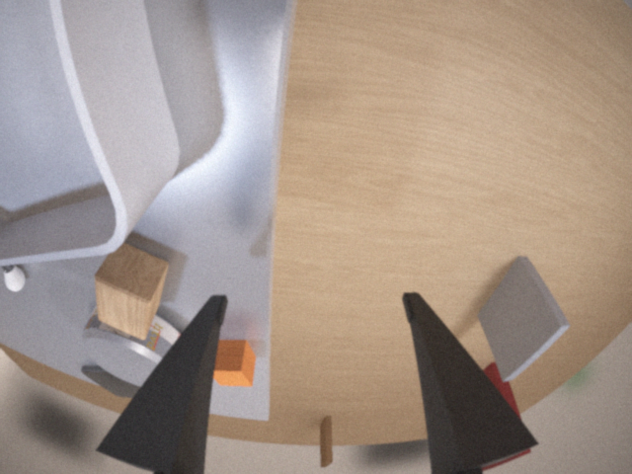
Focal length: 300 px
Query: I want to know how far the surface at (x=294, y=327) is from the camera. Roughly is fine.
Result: around 1.61m
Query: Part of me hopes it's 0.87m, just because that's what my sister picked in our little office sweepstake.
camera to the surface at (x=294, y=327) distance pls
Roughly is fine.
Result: around 1.61m
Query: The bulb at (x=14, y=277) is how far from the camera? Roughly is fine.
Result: around 0.15m
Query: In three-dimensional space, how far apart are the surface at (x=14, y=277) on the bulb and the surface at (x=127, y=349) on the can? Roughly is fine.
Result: around 0.13m
